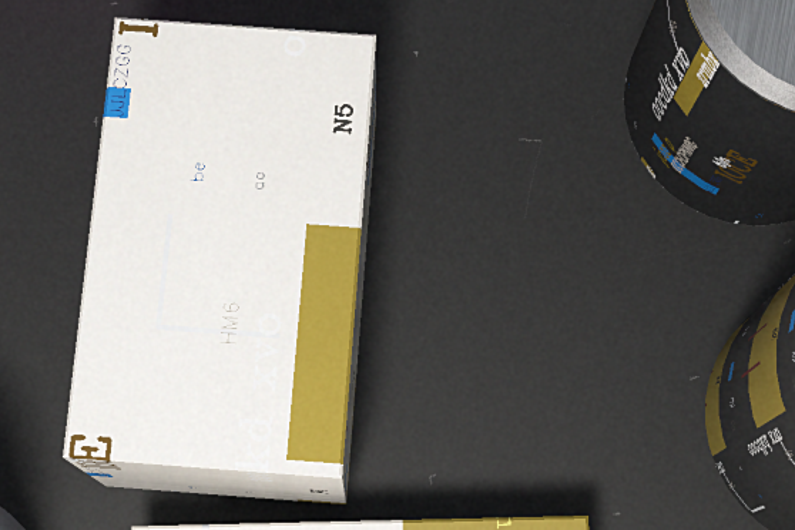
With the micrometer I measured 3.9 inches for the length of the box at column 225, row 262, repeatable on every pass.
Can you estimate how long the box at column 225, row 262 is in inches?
3.9 inches
